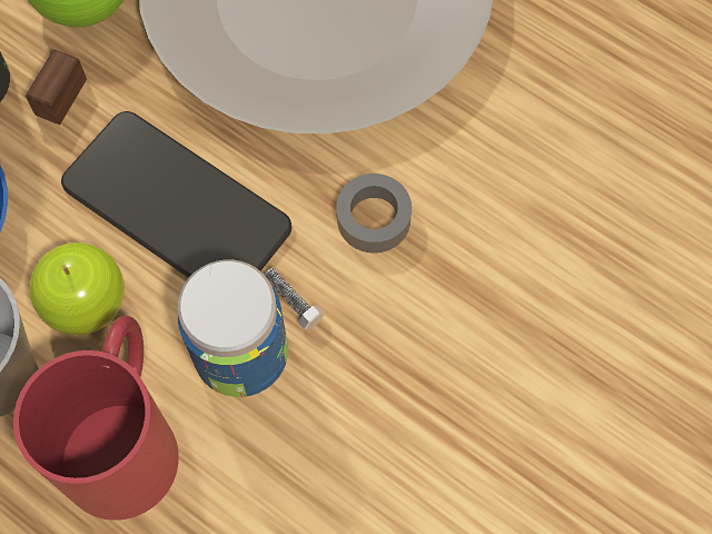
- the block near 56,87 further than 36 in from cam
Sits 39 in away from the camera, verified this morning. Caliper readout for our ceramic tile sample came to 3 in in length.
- Yes.
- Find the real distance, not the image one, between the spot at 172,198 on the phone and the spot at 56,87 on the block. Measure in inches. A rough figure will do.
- Approx. 5 in.
